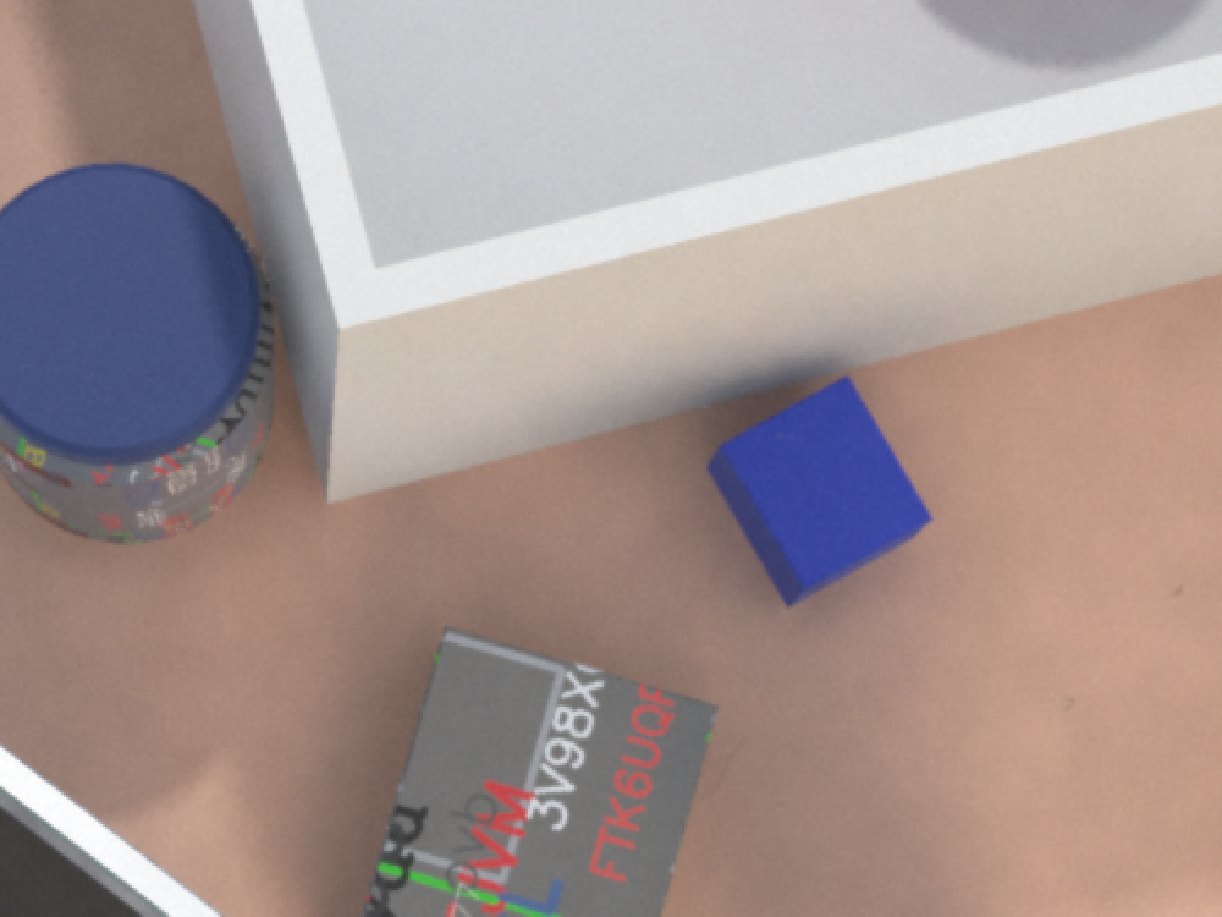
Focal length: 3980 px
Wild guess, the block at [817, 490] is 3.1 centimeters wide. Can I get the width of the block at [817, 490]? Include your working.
Depth ≈ 96.7 cm
Opposite edges: (746, 532), (889, 448)
Size in the image = √((889 - 746)² + (532 - 448)²) = 166 px
Physical size = depth × size in the image / focal length = 96.7 × 166 / 3980 = 4.0 cm
